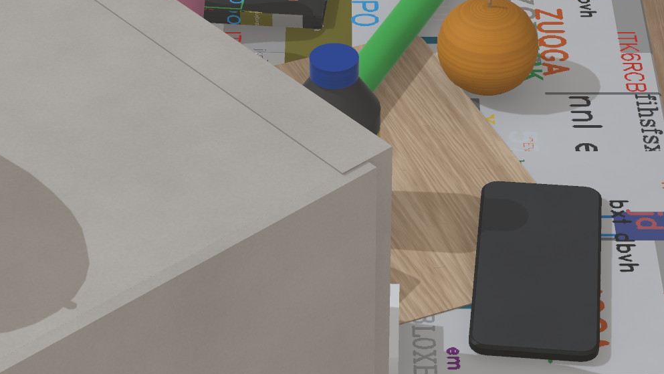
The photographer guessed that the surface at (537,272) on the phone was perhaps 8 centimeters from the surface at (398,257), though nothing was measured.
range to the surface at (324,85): 127.7 centimeters
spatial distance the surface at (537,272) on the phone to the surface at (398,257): 8.9 centimeters
